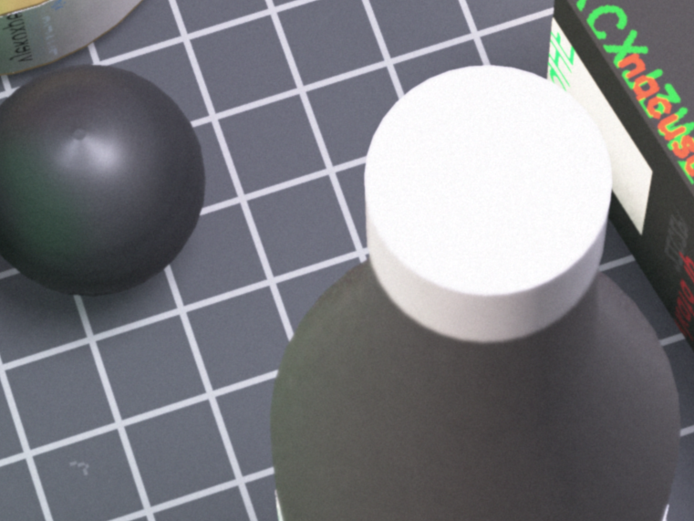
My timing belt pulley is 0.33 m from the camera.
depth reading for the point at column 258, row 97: 0.69 m
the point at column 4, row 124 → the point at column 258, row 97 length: 0.06 m
